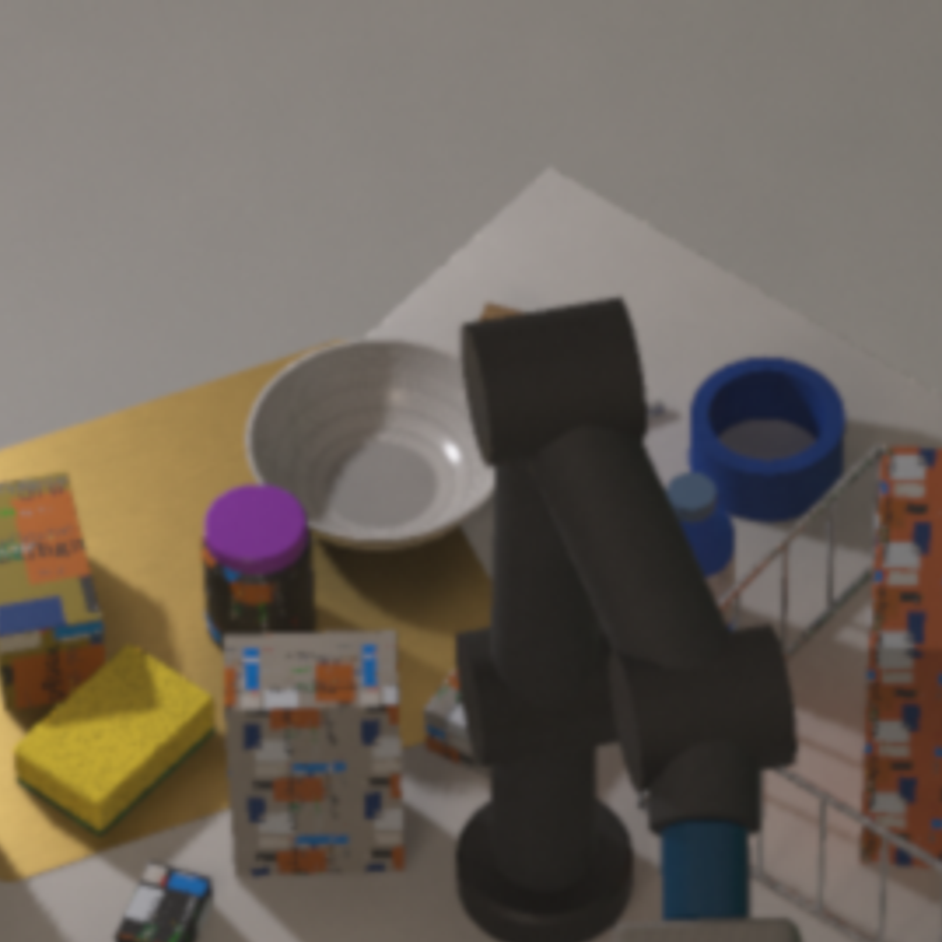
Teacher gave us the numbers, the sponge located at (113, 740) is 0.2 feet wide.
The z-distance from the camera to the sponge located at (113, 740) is 12.1 feet.
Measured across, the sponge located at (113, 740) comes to 0.2 feet.
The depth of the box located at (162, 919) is 11.9 feet.
